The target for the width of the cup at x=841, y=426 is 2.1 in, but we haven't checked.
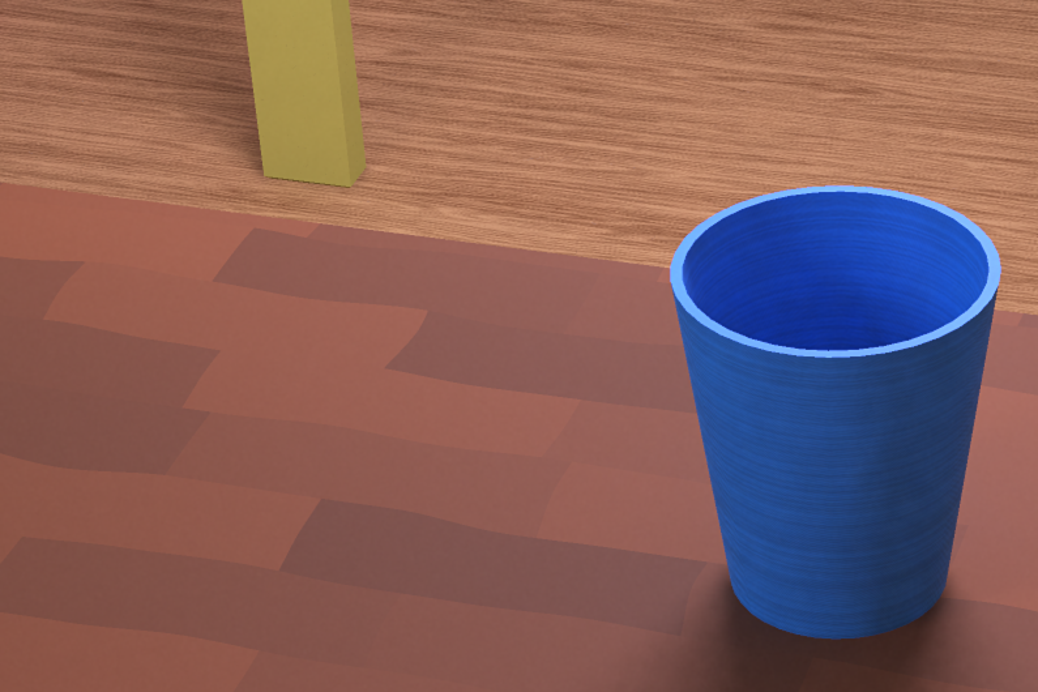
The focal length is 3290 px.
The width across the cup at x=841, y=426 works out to 2.9 in.
